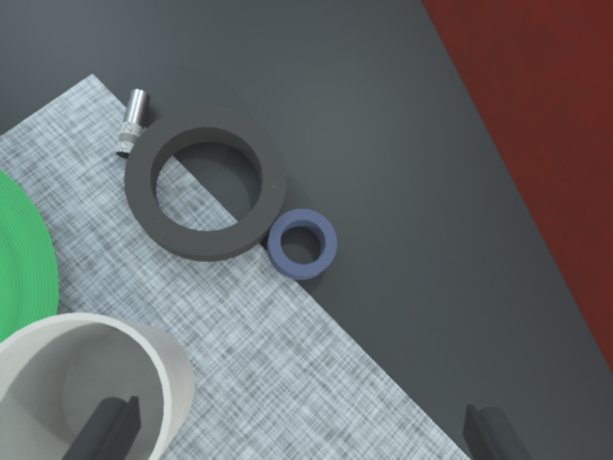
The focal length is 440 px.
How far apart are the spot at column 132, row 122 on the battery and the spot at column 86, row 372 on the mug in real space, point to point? About 17.2 cm
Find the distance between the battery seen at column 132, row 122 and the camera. About 31.7 cm
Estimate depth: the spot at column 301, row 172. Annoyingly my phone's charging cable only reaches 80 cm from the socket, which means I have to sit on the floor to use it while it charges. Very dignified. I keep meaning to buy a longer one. About 34.5 cm
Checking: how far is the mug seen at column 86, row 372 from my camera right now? About 28.2 cm
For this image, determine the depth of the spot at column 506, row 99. About 56.8 cm
